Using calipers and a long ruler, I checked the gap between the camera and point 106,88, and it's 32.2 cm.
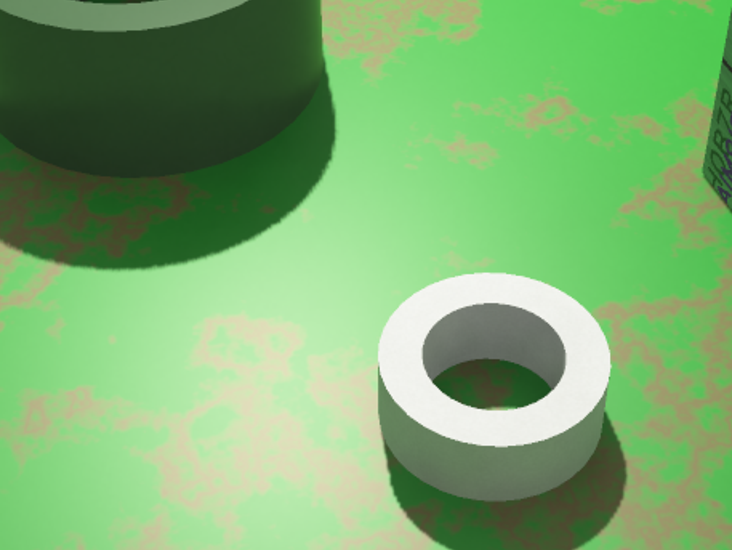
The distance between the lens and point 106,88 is 32.2 cm.
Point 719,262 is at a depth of 31.9 cm.
